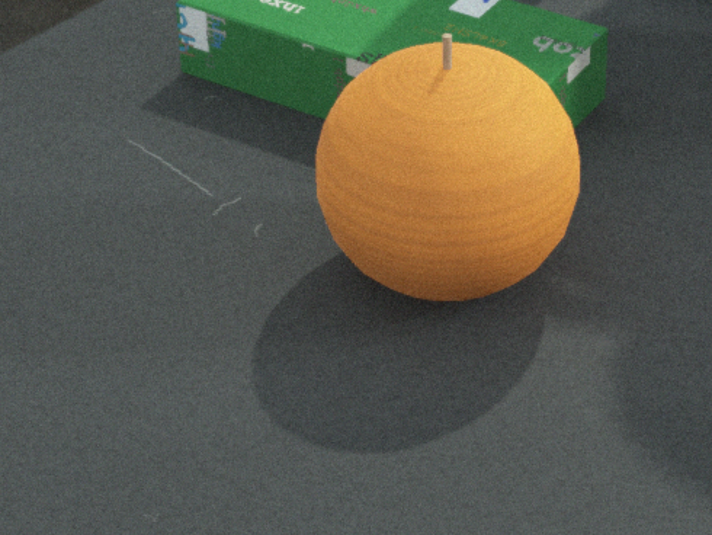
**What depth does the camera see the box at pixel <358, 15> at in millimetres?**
Relative to the camera, the box at pixel <358, 15> sits at a depth of 748 millimeters.

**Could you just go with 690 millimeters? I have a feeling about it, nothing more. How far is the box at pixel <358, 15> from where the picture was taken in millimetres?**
The camera sees the box at pixel <358, 15> at a depth of 748 millimeters.

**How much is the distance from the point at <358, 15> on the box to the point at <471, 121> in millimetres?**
Measured in 3D, the distance from the point at <358, 15> on the box to the point at <471, 121> is 129 millimeters.

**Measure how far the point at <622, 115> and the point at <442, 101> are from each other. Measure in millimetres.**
The segment joining the point at <622, 115> and the point at <442, 101> has a length of 130 millimeters.

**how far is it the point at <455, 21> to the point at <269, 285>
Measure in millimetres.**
Measured point to point, the point at <455, 21> and the point at <269, 285> are 119 millimeters apart.

